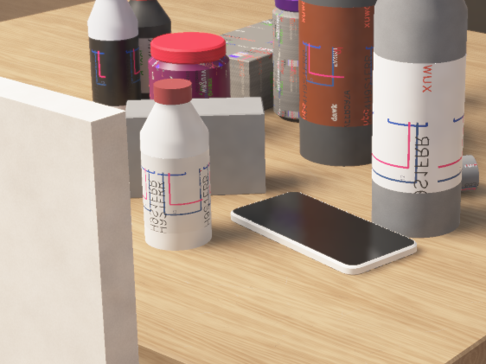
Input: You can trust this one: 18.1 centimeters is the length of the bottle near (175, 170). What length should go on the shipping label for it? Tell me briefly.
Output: 18.1 centimeters end to end.
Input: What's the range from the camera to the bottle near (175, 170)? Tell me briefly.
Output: It's 133.5 centimeters away.
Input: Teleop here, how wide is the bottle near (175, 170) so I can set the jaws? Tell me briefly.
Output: 6.9 centimeters
